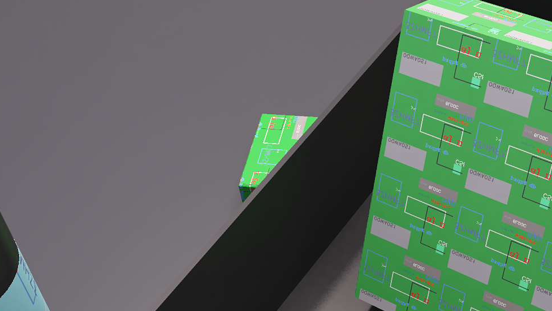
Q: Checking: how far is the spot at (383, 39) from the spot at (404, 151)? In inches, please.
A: Approximately 11.5 inches
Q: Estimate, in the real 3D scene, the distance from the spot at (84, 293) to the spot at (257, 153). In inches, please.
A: Approximately 6.6 inches
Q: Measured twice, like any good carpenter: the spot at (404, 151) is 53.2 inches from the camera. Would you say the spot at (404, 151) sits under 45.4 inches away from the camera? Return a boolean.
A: False
